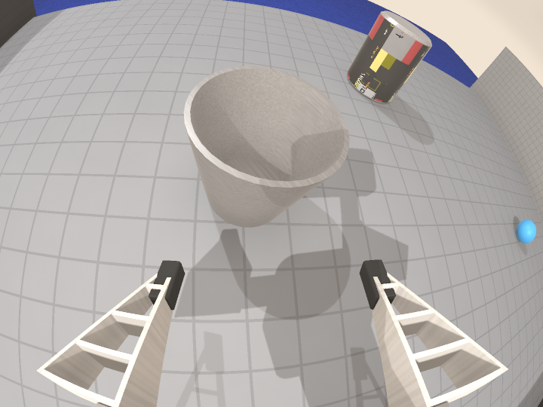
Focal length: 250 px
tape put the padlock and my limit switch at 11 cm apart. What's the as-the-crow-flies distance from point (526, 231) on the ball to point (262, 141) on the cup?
~42.8 cm.
